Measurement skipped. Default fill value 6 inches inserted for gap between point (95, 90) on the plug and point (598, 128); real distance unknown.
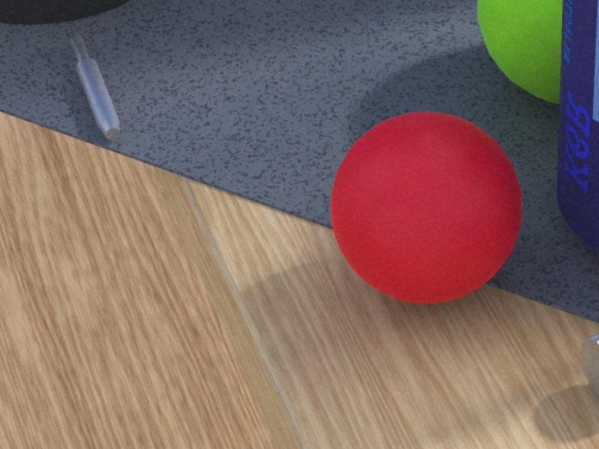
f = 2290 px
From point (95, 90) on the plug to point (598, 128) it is 7 inches.
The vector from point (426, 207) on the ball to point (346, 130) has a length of 4 inches.
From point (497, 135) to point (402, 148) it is 4 inches.
